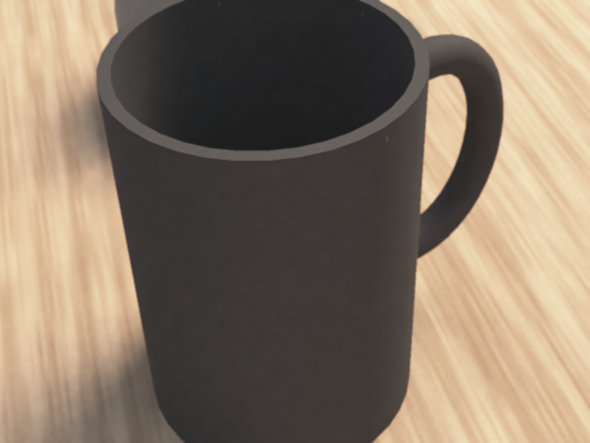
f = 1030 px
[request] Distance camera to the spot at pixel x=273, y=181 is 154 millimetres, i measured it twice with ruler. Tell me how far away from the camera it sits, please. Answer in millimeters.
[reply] 154 millimetres from the camera.
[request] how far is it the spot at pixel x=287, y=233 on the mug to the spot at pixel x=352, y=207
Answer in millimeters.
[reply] 11 millimetres
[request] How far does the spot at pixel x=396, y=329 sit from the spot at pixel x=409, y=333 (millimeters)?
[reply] Straight line: 11 millimetres.
